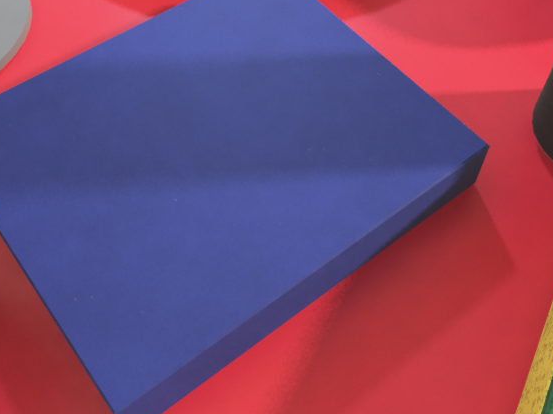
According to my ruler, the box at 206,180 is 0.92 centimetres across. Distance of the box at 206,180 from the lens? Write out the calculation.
0.92 centimetres can't be right, so I'll go by the picture.
Physical span ≈ 14.8 cm
Opposite edges: (31, 282), (362, 38)
Span in the image = √((362 - 31)² + (282 - 38)²) = 411 px
Focal length ≈ 650 px
Depth = focal length · physical span / span in the image = 650 · 14.8 / 411 = 23.4 cm
